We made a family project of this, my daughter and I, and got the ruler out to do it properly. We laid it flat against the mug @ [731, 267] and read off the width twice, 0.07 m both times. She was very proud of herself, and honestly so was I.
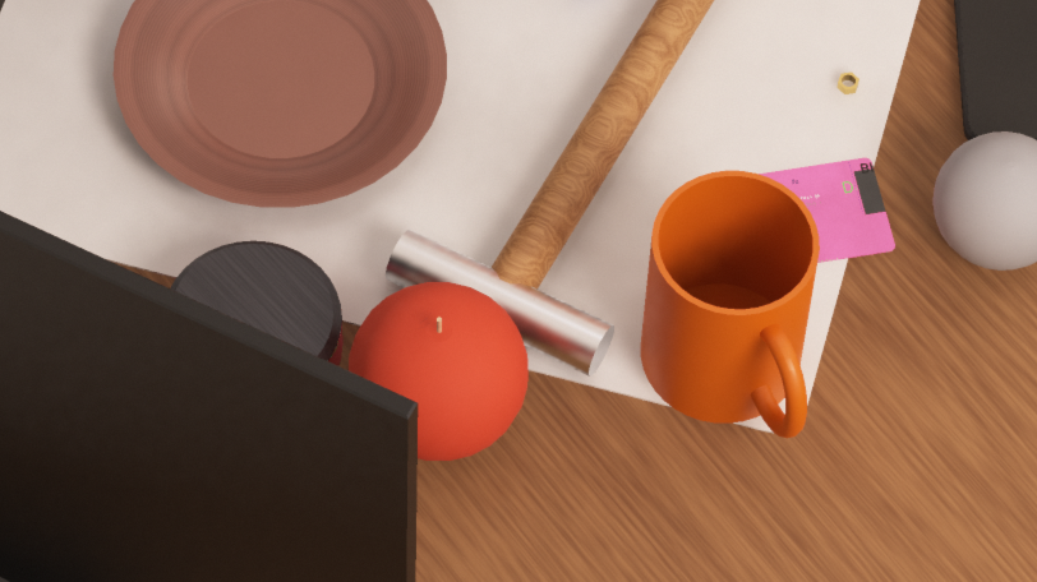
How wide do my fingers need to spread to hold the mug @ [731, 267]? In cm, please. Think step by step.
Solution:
Physical size ≈ 7.0 cm (as stated)
So the width is 7.0 cm.
